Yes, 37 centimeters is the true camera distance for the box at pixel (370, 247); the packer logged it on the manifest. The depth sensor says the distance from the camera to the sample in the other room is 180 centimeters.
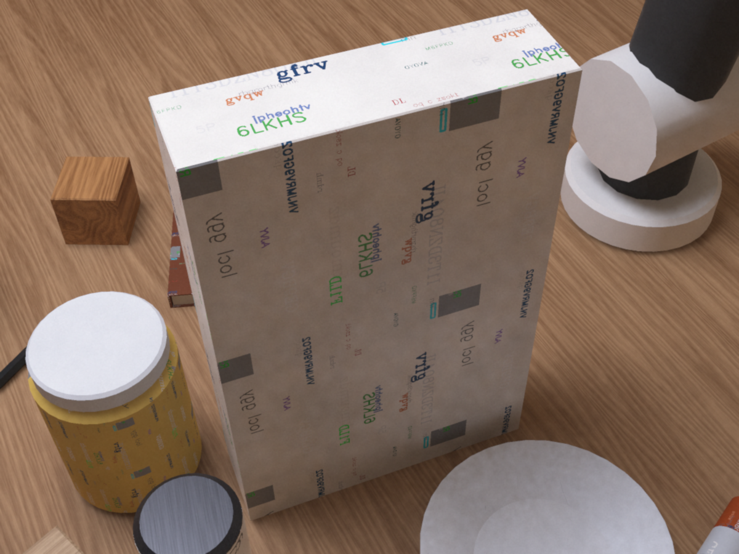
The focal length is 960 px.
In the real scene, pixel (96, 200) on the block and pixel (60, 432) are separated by 19.1 centimeters, point to point.
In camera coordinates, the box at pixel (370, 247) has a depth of 37 centimeters.
